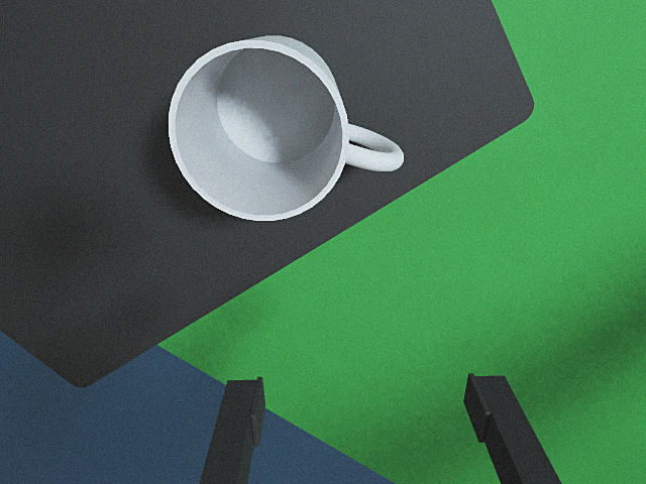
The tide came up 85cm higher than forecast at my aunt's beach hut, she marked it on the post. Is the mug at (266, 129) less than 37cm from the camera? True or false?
True

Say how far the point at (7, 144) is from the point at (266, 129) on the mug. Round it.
18cm

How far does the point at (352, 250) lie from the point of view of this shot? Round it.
33cm

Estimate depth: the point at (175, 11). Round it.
25cm

